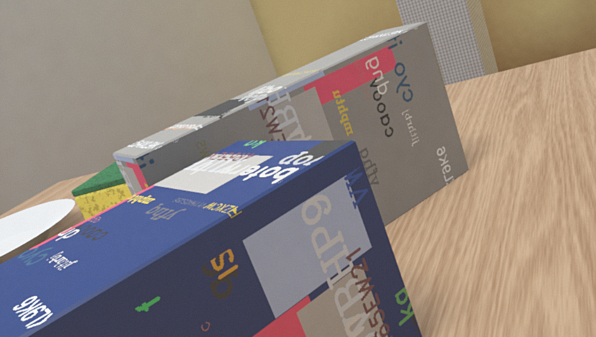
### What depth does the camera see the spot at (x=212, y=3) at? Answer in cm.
I'd estimate 429.6 centimetres.

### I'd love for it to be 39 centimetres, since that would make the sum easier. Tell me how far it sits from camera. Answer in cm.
Close to 429.6 centimetres.

